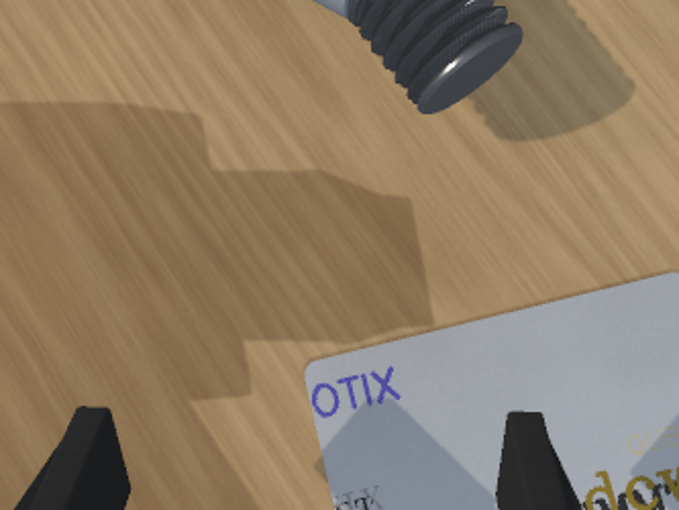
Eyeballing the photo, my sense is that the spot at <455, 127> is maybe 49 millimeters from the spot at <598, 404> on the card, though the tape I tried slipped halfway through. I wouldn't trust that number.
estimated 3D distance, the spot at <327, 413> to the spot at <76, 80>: 97 millimeters
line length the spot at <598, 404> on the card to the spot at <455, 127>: 68 millimeters
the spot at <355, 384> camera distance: 160 millimeters
